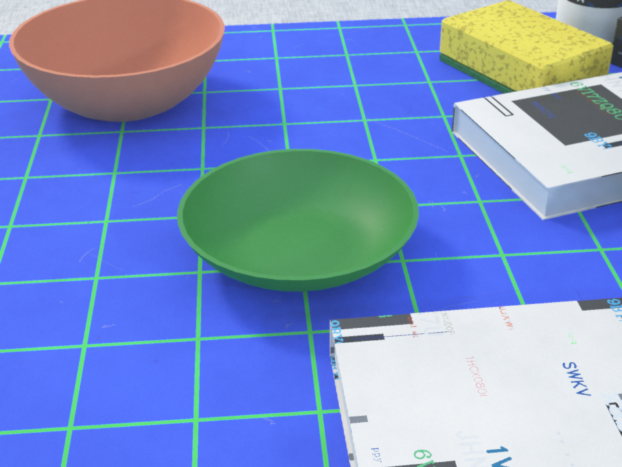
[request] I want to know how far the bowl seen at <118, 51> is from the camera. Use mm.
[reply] roughly 741 mm
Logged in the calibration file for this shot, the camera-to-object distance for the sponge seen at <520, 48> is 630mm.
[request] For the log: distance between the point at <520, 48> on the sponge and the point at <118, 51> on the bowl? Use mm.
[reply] roughly 276 mm
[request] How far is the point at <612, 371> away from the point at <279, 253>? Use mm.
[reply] roughly 177 mm
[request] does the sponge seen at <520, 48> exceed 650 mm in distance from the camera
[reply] no
